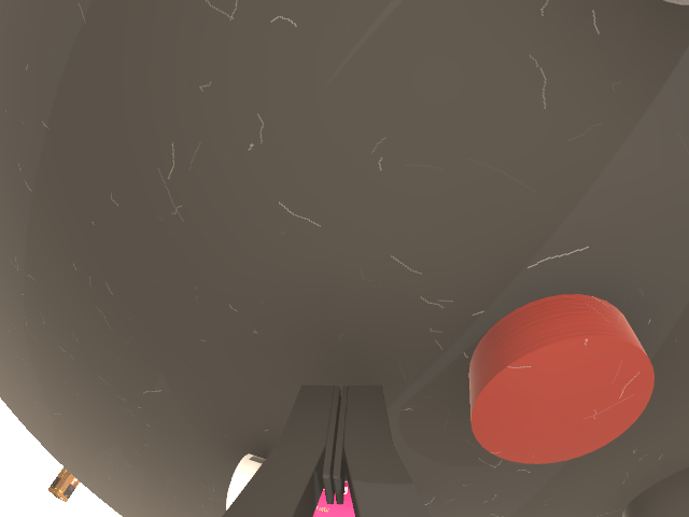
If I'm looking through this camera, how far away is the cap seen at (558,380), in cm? 7.8 cm.
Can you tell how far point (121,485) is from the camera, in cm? 26.7 cm.
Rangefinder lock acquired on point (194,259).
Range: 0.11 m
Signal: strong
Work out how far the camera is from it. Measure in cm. 11 cm.
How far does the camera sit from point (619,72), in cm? 6 cm.
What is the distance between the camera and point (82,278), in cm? 13.1 cm.
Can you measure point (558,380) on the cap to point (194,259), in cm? 10.8 cm.
